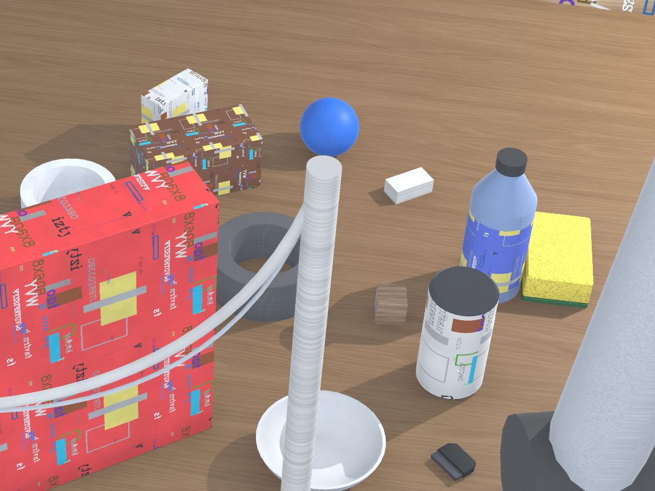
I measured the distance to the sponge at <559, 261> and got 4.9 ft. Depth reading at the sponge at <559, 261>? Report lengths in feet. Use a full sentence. The sponge at <559, 261> has a depth from the camera of 4.9 ft.
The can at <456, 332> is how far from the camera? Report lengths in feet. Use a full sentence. The distance from the camera to the can at <456, 332> is 4.4 ft.
